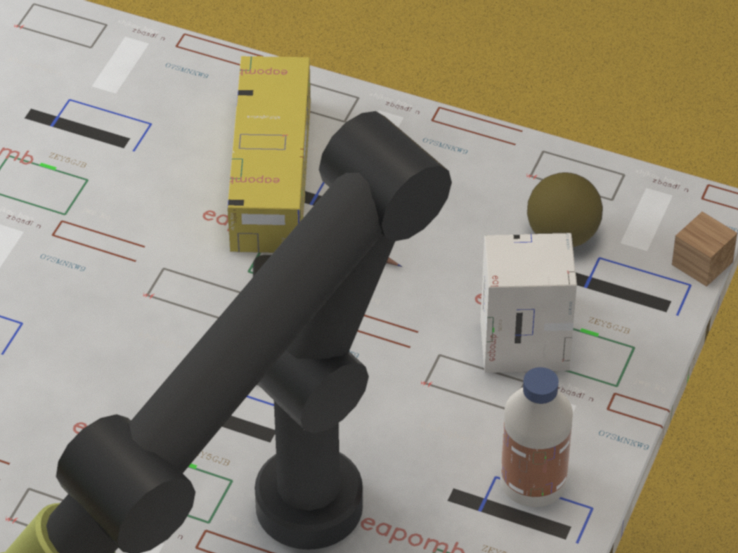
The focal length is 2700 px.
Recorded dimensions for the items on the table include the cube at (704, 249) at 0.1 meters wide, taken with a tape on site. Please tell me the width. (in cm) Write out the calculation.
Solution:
Physical size = 10.0 cm (from the question)
Answer: 10.0 cm
